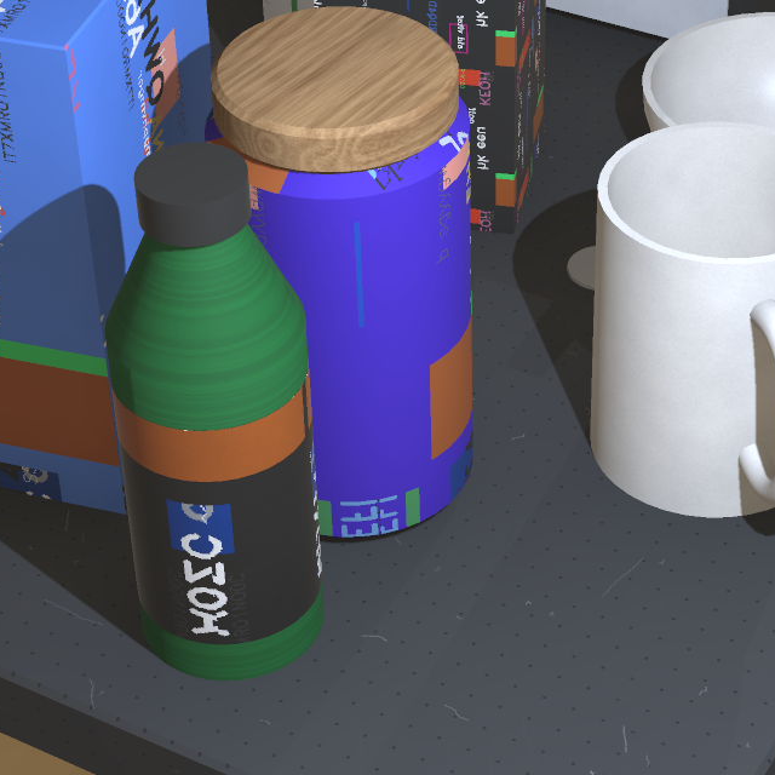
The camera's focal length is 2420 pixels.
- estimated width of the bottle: 0.054 metres
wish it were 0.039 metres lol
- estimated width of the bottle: 0.054 metres
